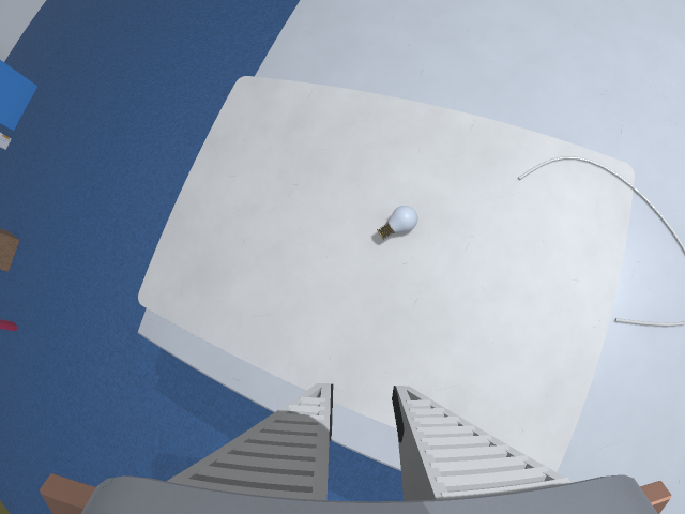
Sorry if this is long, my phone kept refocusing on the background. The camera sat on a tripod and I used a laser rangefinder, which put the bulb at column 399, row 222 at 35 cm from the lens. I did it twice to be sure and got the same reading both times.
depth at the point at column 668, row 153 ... 32 cm
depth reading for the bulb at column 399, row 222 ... 35 cm
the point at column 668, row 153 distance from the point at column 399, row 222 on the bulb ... 30 cm
